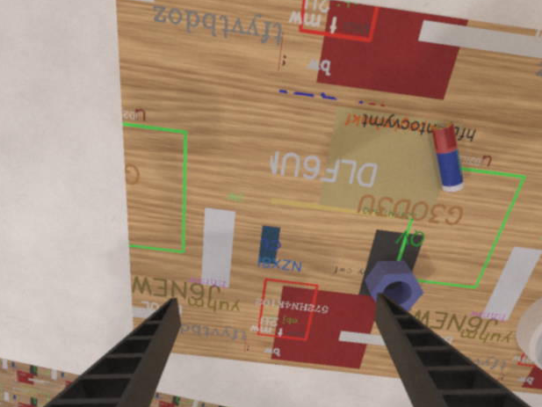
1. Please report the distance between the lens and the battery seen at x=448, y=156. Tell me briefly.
Roughly 0.218m.
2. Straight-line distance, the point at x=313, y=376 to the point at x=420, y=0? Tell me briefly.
roughly 0.344m
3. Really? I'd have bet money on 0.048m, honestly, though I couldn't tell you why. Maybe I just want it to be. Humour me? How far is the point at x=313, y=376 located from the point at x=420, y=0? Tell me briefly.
Around 0.344m.
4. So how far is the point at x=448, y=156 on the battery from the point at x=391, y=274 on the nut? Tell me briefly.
Straight line: 0.101m.
